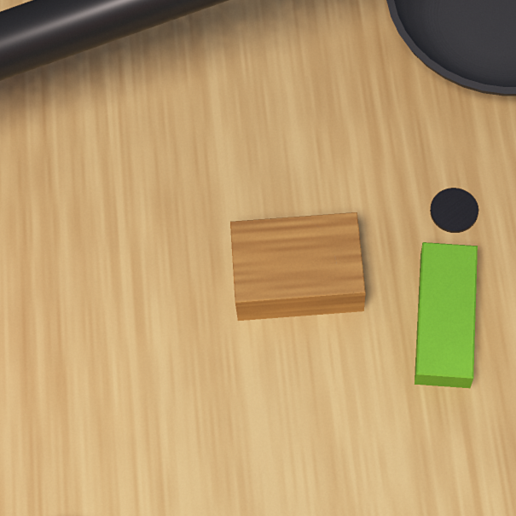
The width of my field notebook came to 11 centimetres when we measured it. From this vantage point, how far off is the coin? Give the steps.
Real size ≈ 1.9 cm
Edges: (430, 210), (478, 210)
Size in the image = 478 - 430 = 48 px
Focal length ≈ 1380 px
Depth = focal length * real size / size in the image = 1380 * 1.9 / 48 = 54.6 cm
